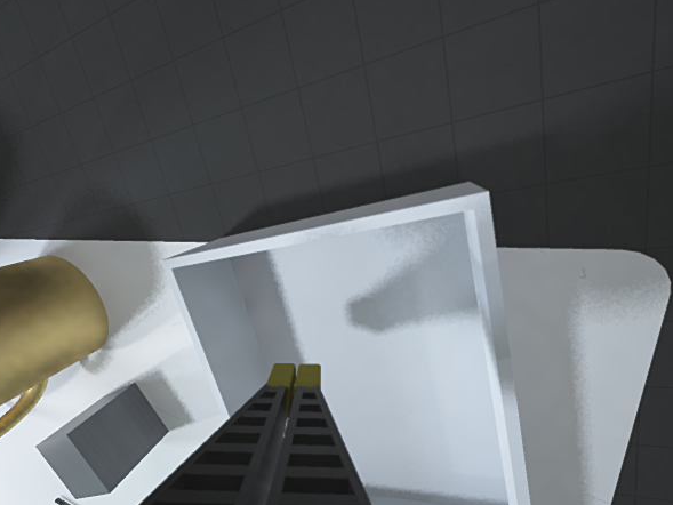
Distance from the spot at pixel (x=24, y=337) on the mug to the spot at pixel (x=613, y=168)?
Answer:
A straight line from the spot at pixel (x=24, y=337) on the mug to the spot at pixel (x=613, y=168) would be 25.4 centimetres long.
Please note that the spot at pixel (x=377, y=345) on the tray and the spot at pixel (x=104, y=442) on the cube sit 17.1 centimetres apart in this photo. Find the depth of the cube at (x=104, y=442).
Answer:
Along the camera's viewing axis, the cube at (x=104, y=442) is 16.6 centimetres out.
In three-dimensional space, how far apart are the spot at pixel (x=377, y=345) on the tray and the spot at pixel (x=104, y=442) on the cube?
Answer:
From the spot at pixel (x=377, y=345) on the tray to the spot at pixel (x=104, y=442) on the cube it is 17.1 centimetres.
